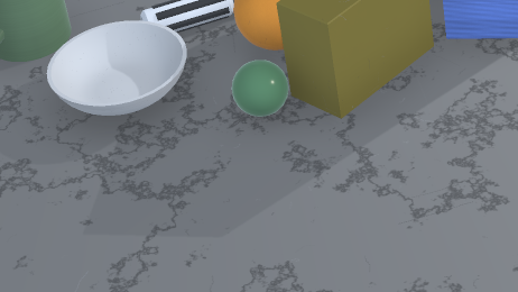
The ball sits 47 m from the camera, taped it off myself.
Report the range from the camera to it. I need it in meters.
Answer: About 1.23 m, going by the photo. Is 47 m a typo?
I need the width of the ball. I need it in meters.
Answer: 0.04 m
